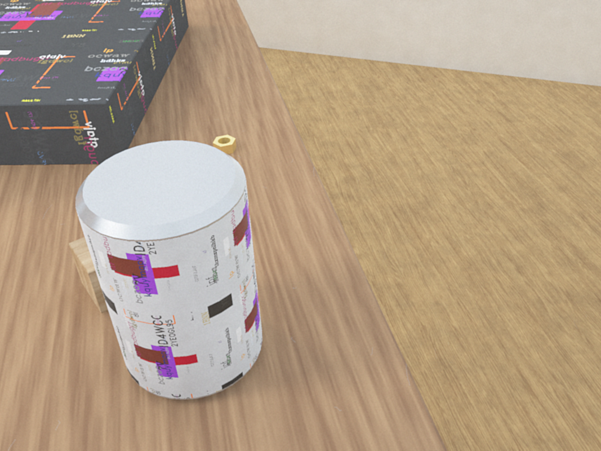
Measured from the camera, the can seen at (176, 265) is 250 mm away.
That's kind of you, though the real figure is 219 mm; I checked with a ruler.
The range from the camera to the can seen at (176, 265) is 219 mm.
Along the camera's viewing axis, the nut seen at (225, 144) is 428 mm out.
